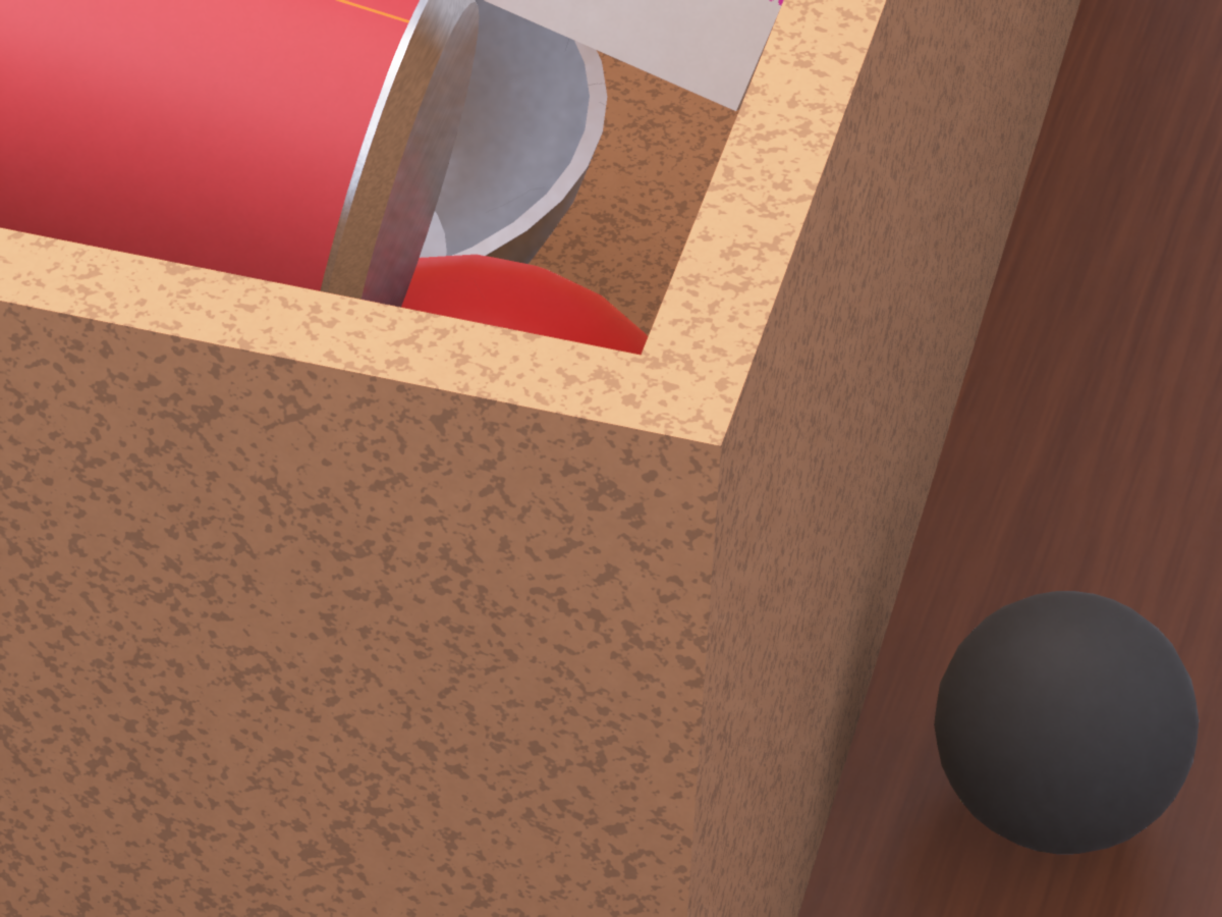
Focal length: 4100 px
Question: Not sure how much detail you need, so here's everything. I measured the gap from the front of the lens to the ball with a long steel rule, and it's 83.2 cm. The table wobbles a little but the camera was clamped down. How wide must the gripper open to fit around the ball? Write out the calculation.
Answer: Distance from the camera ≈ 83.2 cm (from the question)
Endpoints: (949, 664), (1183, 781)
Span in the image = √((1183 - 949)² + (781 - 664)²) = 262 px
Actual span = distance from the camera · span in the image / focal length = 83.2 · 262 / 4100 = 5.3 cm
